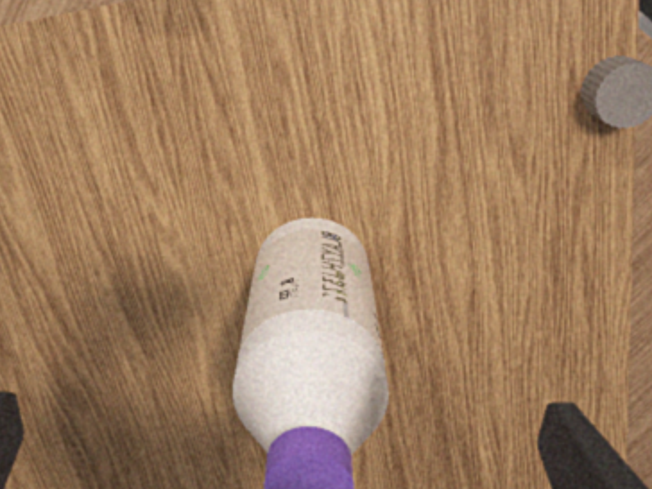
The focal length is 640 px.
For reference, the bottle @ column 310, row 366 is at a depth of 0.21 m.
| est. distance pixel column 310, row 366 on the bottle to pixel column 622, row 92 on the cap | 0.167 m |
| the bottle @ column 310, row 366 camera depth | 0.21 m |
